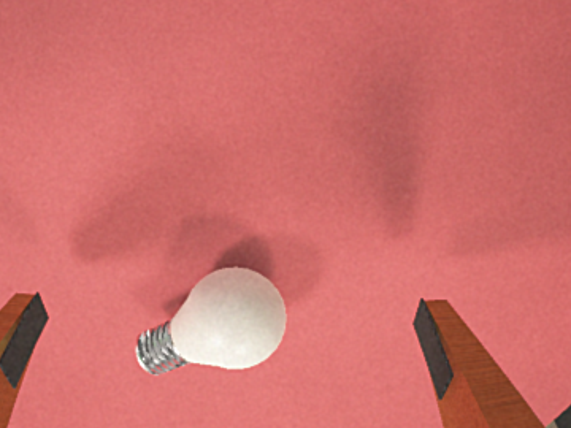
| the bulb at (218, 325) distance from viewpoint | 0.097m. |
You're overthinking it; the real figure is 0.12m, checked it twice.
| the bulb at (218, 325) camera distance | 0.12m. |
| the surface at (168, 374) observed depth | 0.177m. |
